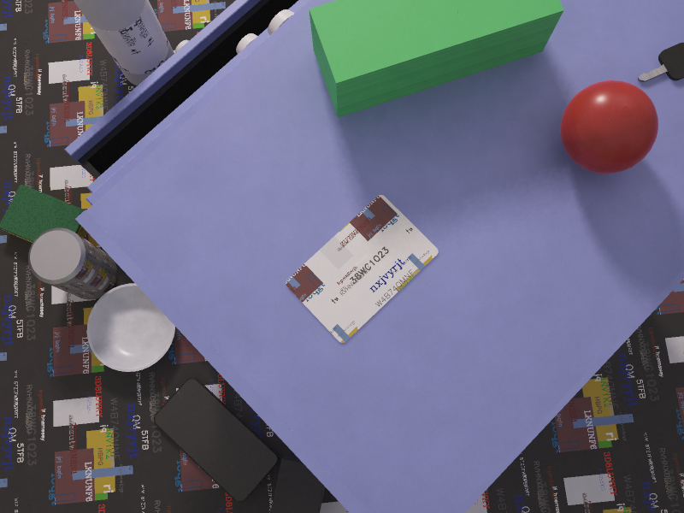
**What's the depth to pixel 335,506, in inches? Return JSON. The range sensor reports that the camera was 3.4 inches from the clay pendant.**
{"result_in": 34.3}

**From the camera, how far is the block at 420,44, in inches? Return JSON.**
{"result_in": 17.1}

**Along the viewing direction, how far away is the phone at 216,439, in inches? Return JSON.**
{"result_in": 34.8}

